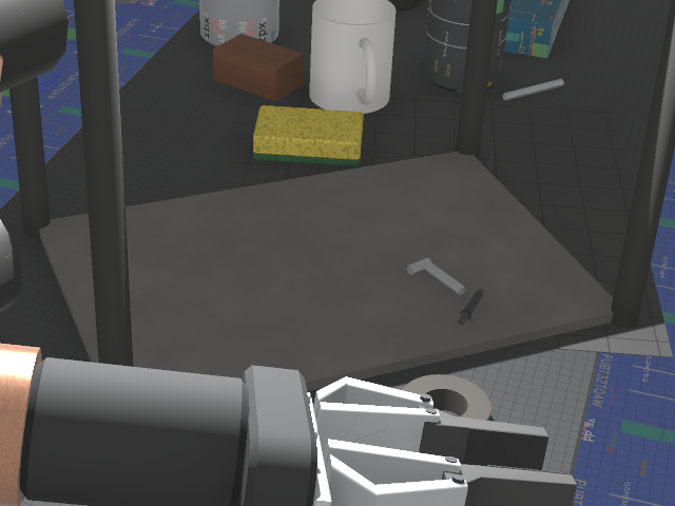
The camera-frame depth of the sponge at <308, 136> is 47 inches.
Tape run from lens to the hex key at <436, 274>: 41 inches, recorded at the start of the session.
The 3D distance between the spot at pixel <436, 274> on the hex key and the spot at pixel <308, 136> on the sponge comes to 9 inches.
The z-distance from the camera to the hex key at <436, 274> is 41 inches.
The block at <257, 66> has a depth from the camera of 51 inches.
